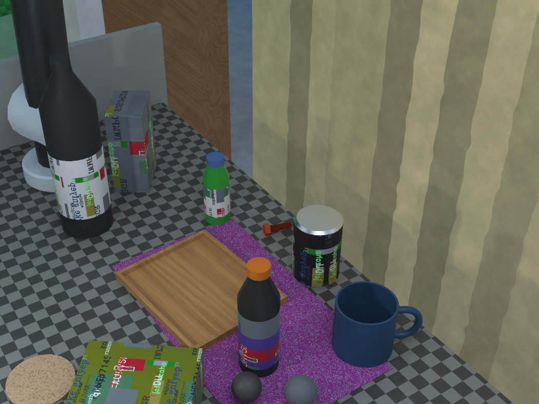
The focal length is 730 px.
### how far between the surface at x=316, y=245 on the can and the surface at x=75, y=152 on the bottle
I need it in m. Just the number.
0.4

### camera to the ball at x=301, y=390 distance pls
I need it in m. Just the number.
0.921

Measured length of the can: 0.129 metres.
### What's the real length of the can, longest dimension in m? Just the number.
0.129

